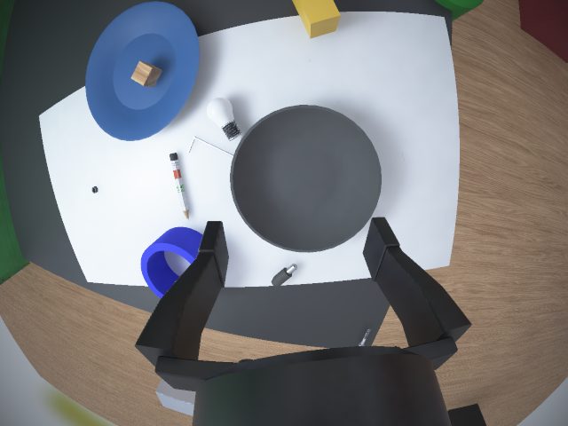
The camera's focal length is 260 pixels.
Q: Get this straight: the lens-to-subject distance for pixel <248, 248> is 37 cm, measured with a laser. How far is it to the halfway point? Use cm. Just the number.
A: 18.5
